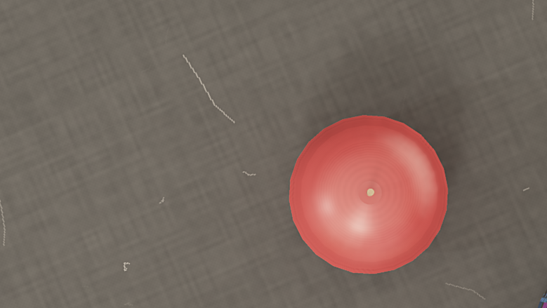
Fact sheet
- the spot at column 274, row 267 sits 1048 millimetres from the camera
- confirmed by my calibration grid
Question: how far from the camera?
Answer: 1048 millimetres.

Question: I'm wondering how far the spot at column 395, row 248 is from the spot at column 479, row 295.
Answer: 73 millimetres.

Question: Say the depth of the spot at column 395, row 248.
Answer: 992 millimetres.

